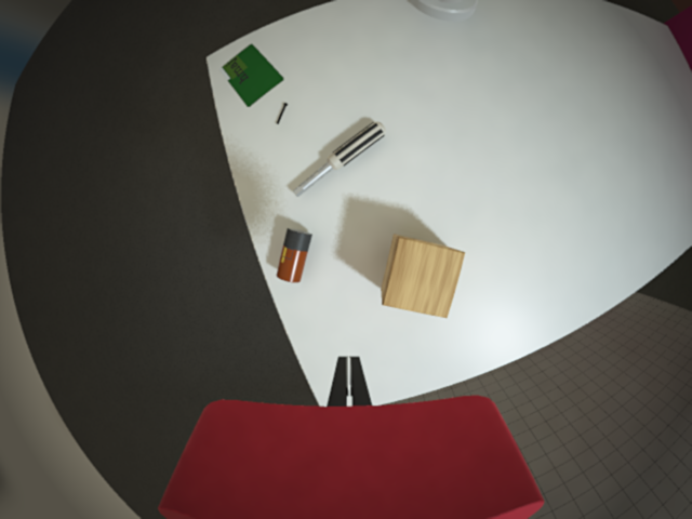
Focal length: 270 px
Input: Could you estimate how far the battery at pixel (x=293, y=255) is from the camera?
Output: about 25.5 centimeters
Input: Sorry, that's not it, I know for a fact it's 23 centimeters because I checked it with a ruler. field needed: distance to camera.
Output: 23 centimeters
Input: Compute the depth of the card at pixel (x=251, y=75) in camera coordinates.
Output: about 23.3 centimeters
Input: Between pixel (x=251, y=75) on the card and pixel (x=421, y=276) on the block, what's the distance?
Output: about 26.7 centimeters
